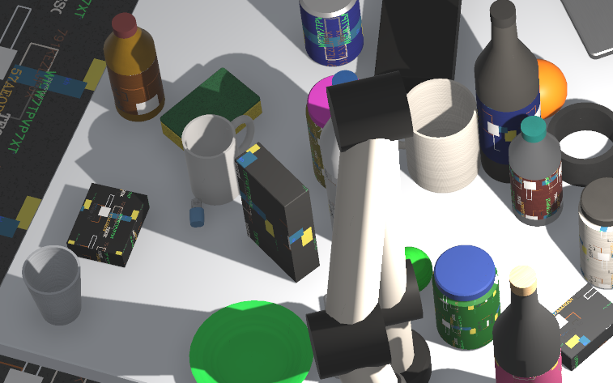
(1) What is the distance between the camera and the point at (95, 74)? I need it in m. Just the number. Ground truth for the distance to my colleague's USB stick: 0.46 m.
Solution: 5.53
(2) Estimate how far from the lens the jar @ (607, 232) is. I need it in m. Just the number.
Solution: 4.17
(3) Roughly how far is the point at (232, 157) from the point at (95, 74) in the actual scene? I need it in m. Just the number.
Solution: 1.24
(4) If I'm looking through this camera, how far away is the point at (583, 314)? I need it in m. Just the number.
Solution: 4.22
